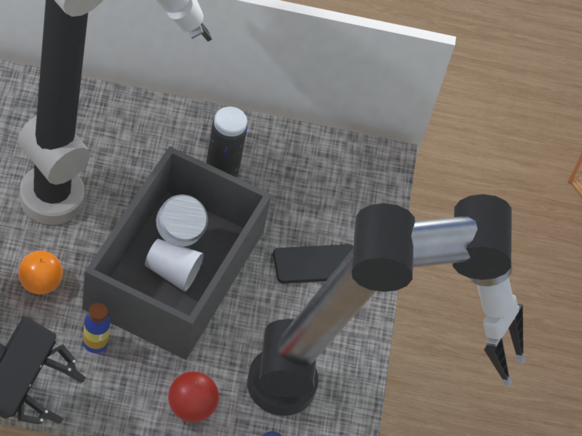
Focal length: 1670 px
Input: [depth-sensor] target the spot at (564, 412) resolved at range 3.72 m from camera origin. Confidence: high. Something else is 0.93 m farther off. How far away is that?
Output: 4.65 m
